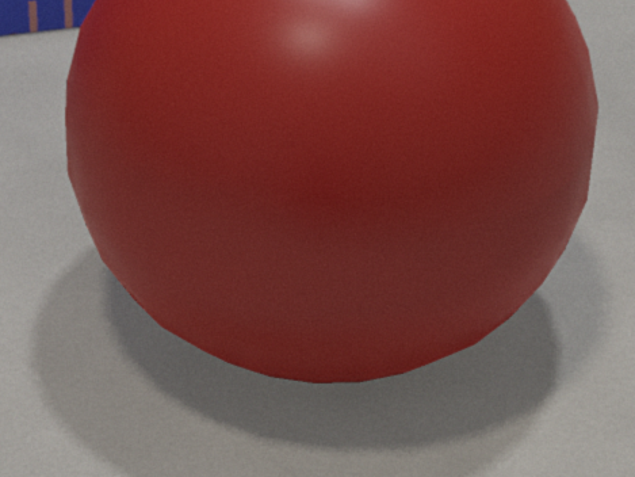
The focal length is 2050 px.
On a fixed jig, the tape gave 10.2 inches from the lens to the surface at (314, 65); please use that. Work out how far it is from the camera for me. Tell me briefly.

According to the information above, 10.2 inches.

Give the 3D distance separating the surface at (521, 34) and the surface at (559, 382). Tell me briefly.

2.4 inches

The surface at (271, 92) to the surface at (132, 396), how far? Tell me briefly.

It comes to 2.4 inches.

